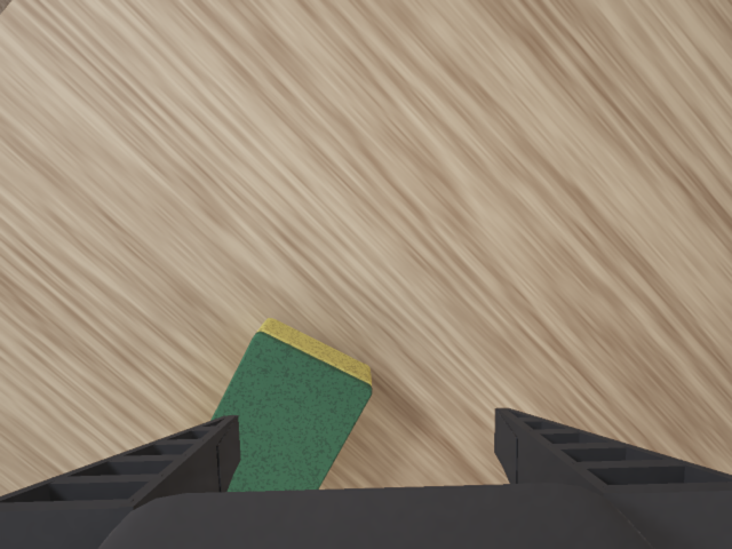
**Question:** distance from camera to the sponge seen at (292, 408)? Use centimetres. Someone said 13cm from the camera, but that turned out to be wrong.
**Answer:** 20.9

